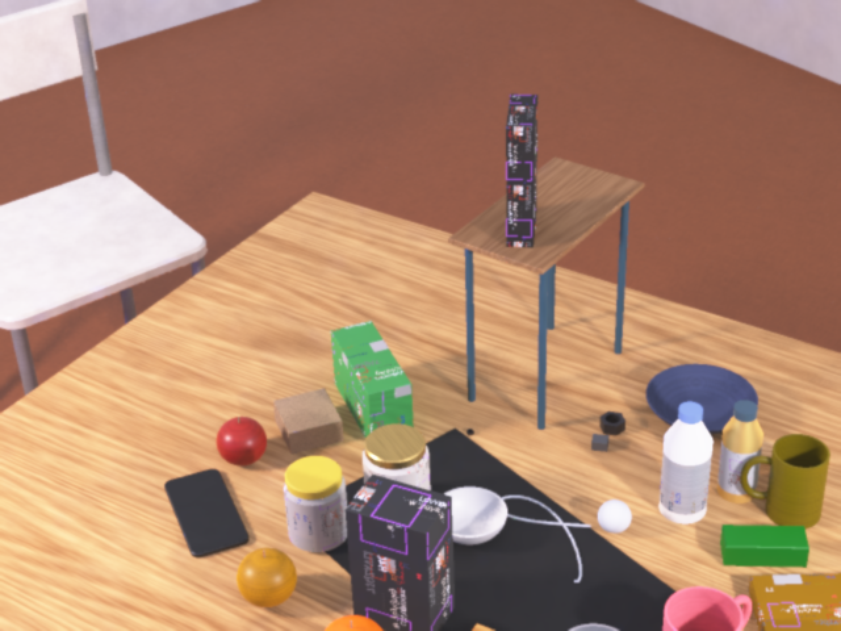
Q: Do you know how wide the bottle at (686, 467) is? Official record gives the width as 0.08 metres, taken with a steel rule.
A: 0.08 metres
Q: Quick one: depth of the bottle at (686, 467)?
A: 2.55 metres
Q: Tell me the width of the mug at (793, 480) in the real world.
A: 0.14 metres
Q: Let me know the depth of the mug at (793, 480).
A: 2.54 metres
